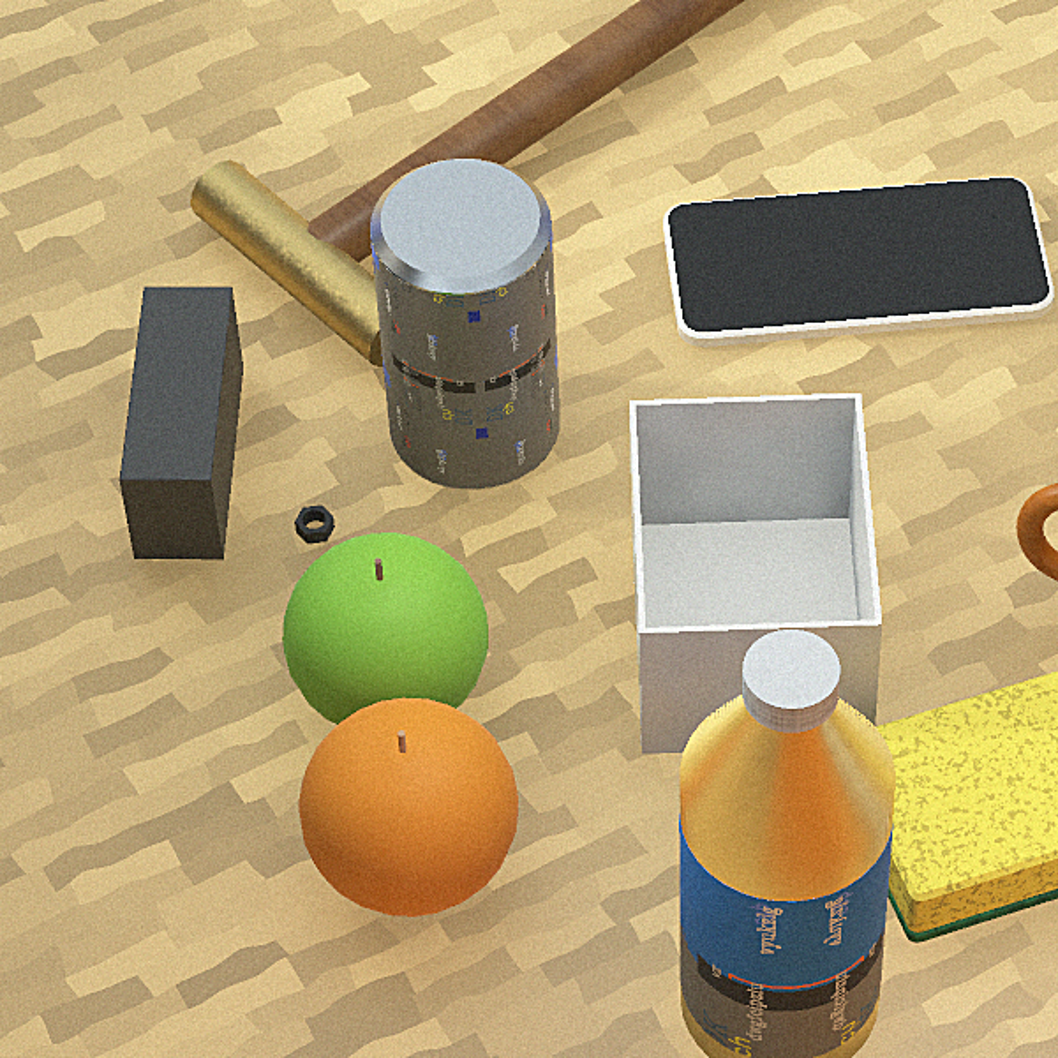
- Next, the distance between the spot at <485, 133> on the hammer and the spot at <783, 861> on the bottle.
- The Euclidean distance from the spot at <485, 133> on the hammer to the spot at <783, 861> on the bottle measures 0.45 m.
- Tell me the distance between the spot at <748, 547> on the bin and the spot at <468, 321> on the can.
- As the crow flies, the spot at <748, 547> on the bin to the spot at <468, 321> on the can is 0.15 m.
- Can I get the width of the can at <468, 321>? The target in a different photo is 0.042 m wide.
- The width across the can at <468, 321> works out to 0.06 m.
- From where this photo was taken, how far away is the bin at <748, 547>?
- Along the camera's viewing axis, the bin at <748, 547> is 1.45 m out.
